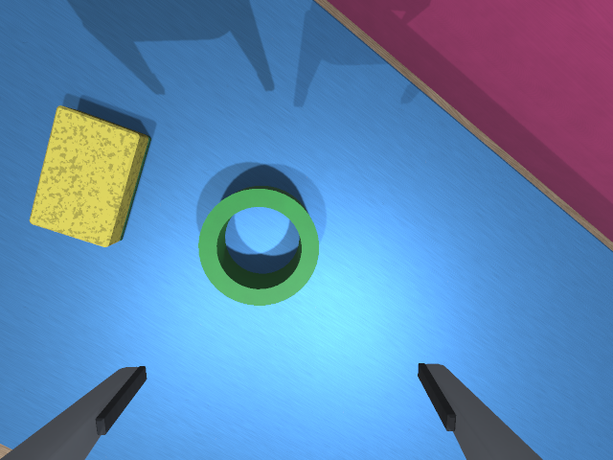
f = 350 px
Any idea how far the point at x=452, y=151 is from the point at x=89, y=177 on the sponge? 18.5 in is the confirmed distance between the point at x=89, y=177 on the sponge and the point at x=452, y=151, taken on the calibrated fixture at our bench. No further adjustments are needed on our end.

18.5 in

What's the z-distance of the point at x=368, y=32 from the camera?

52.3 in

